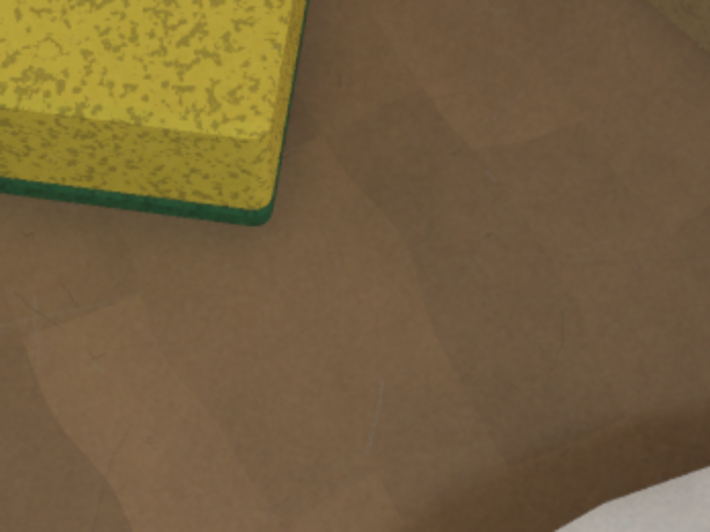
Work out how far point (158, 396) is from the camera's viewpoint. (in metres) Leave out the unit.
0.291
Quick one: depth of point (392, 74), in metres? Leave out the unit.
0.321
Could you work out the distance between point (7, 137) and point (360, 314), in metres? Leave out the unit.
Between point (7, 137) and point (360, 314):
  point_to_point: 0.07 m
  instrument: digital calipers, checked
0.07
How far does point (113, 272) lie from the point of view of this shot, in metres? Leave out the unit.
0.301
